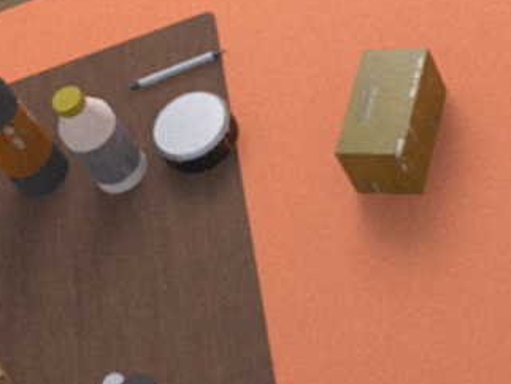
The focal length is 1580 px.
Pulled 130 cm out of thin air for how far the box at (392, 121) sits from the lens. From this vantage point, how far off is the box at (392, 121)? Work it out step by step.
Real size ≈ 9.4 cm
Endpoints: (346, 110), (437, 131)
Apparent size = √((437 - 346)² + (131 - 110)²) = 93 px
Distance = focal length · real size / apparent size = 1580 · 9.4 / 93 = 159.7 cm
